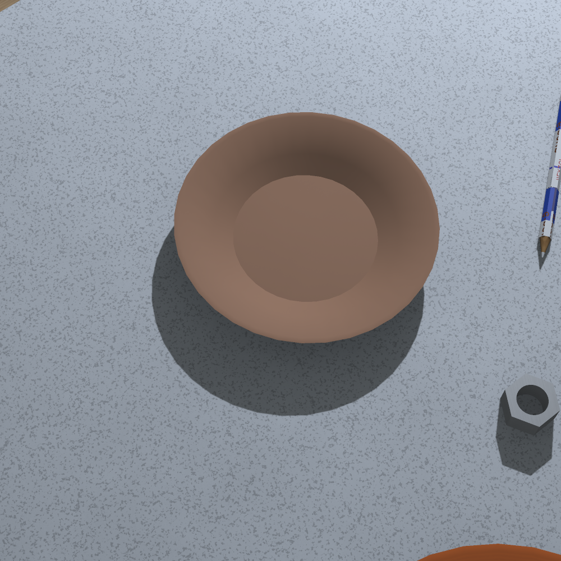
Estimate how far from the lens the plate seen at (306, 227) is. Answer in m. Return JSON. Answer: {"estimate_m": 0.643}
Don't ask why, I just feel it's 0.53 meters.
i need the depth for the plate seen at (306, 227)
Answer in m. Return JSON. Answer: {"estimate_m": 0.643}
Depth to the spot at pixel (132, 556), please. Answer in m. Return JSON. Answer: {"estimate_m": 0.562}
